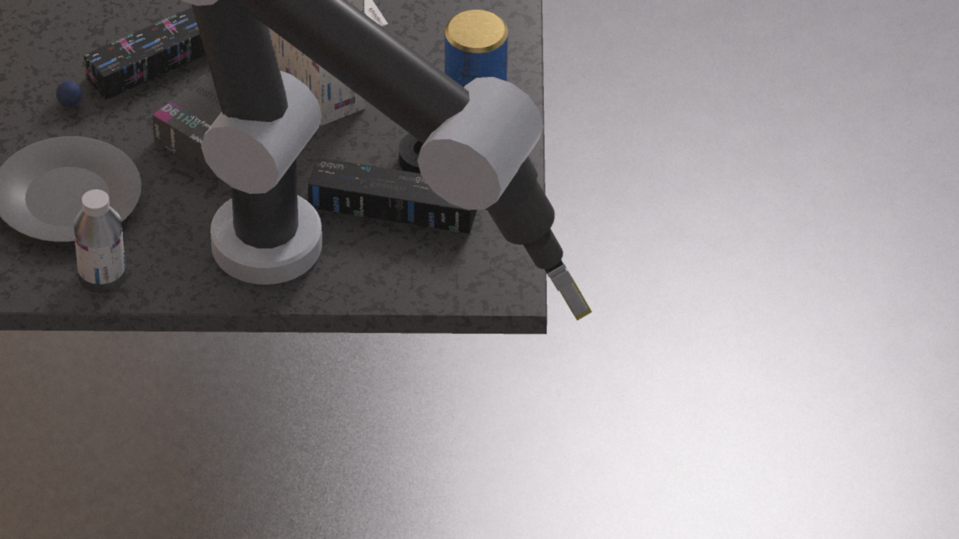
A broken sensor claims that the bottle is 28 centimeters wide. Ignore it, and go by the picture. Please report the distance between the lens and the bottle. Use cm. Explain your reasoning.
Physical size ≈ 5.2 cm
Endpoints: (76, 243), (122, 239)
Size in pixels = sqrt((122 - 76)^2 + (243 - 239)^2) = 46 px
Focal length ≈ 3860 px
Distance = focal length * physical size / size in pixels = 3860 * 5.2 / 46 = 436.3 cm
